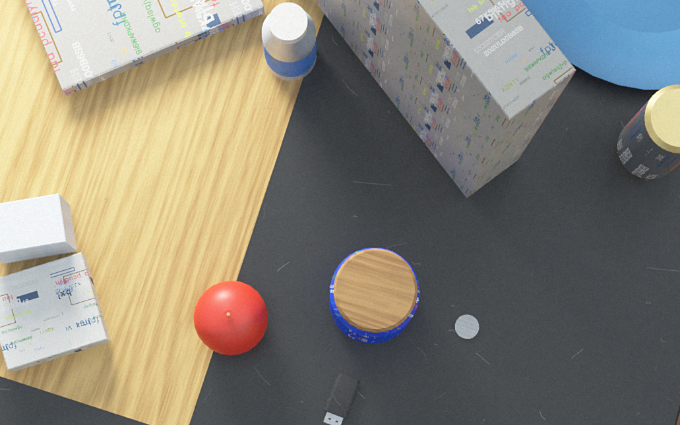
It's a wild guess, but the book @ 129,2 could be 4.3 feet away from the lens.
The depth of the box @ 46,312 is 4.7 feet.
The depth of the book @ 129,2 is 4.8 feet.
